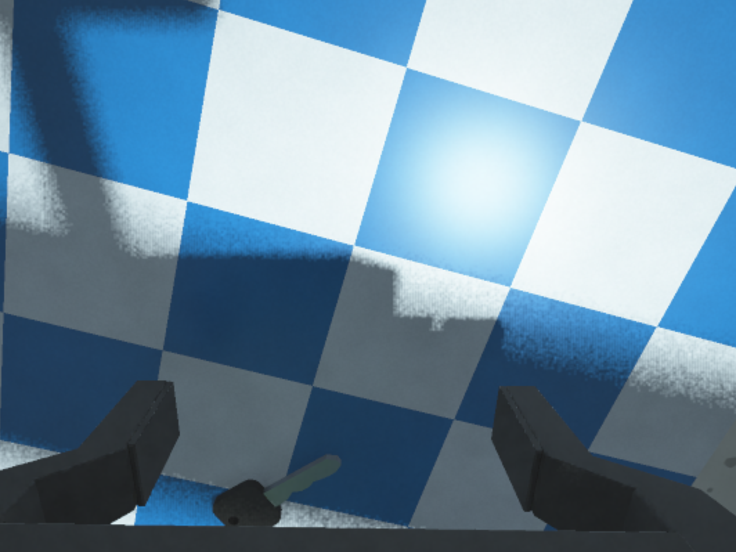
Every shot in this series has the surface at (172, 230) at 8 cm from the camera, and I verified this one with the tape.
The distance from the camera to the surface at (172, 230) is 8 cm.
